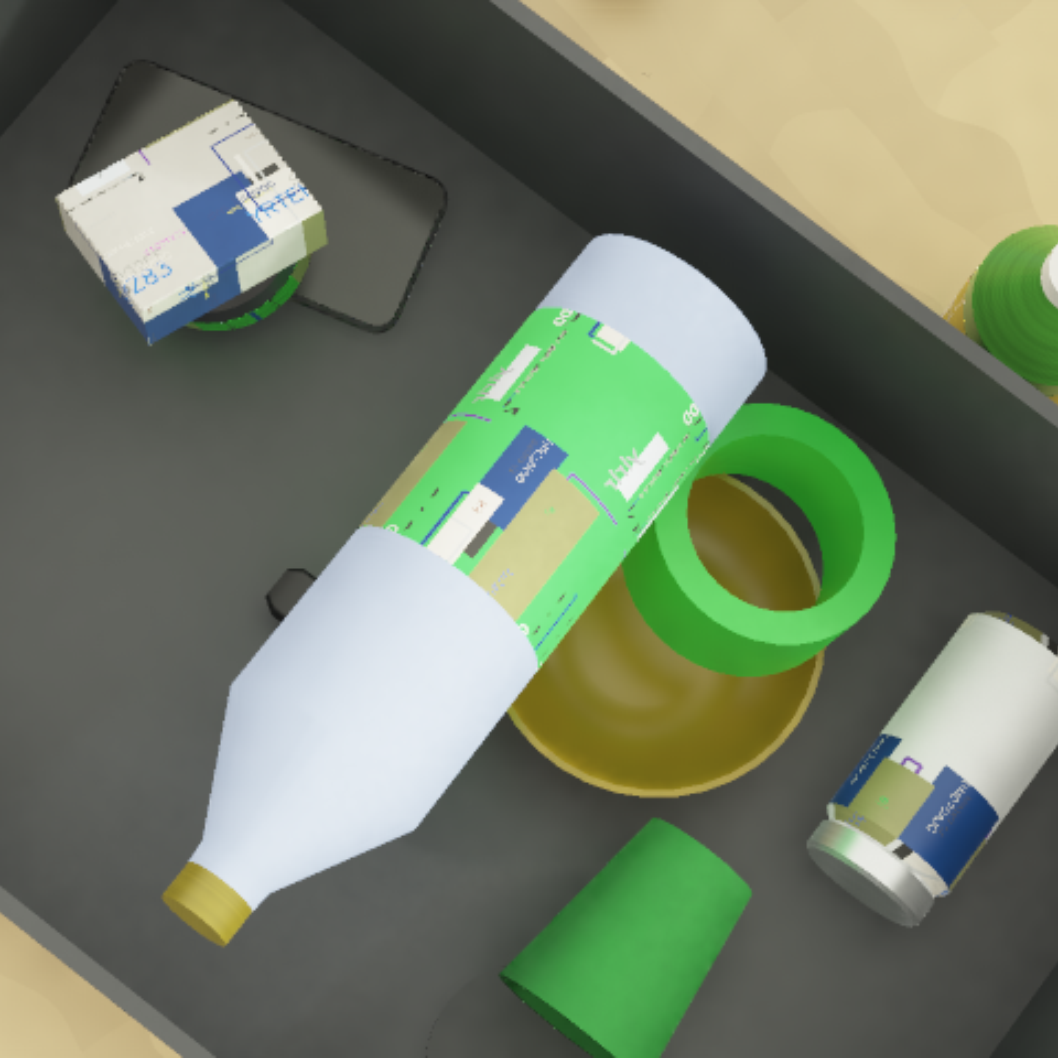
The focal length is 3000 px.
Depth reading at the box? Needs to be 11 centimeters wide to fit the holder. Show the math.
Real span ≈ 9.0 cm
Endpoints: (97, 273), (286, 165)
Span in the image = √((286 − 97)² + (273 − 165)²) = 218 px
Distance = focal length × real span / span in the image = 3000 × 9.0 / 218 = 123.9 cm
